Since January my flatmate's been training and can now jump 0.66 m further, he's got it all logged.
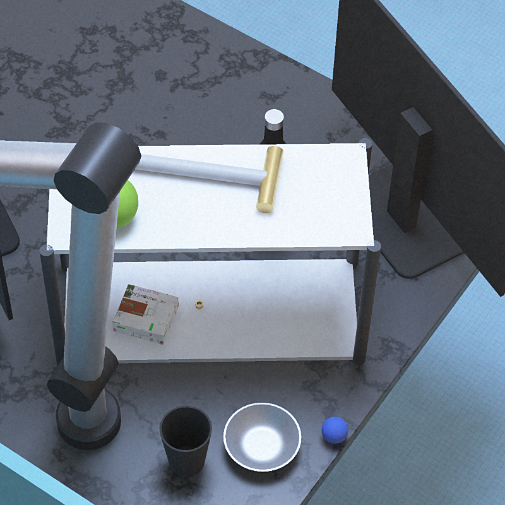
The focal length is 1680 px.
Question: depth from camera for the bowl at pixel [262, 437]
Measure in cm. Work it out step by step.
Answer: Real size ≈ 12.2 cm
Edge pixels: (223, 437), (300, 437)
Apparent size = 300 - 223 = 77 px
Distance = focal length × real size / apparent size = 1680 × 12.2 / 77 = 266.2 cm
